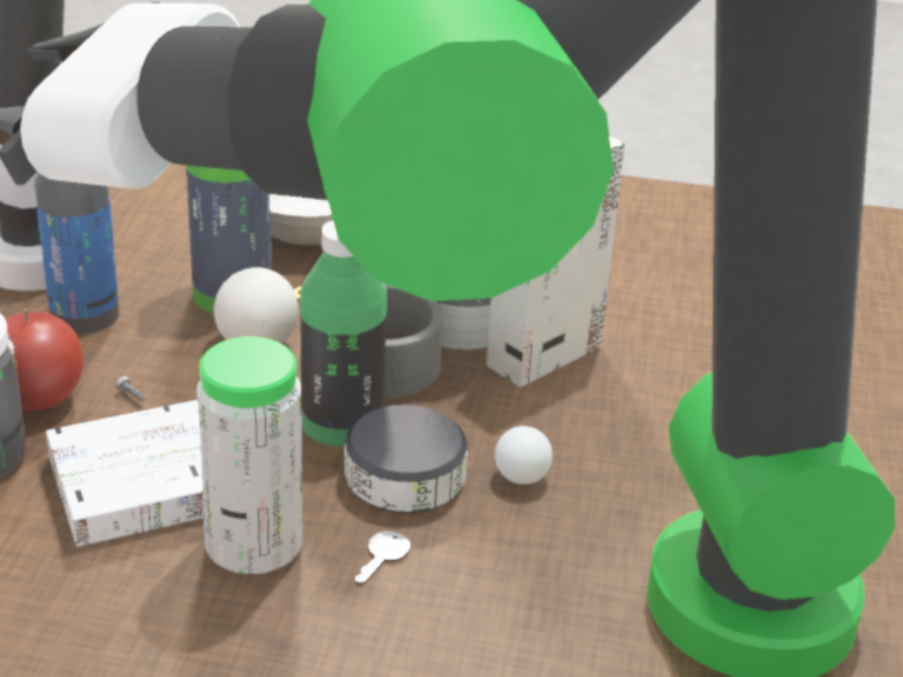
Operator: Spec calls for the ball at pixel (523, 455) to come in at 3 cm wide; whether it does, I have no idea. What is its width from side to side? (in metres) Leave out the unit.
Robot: 0.039
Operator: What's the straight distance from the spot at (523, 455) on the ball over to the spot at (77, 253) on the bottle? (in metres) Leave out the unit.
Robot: 0.389
